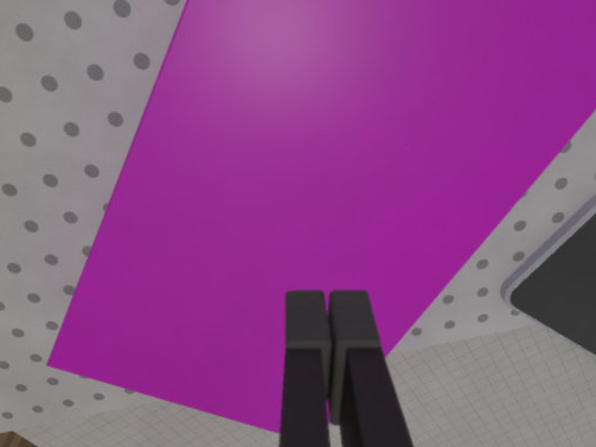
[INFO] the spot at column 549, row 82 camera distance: 14 centimetres
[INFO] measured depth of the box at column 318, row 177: 15.1 centimetres
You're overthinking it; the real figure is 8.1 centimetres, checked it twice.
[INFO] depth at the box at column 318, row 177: 8.1 centimetres
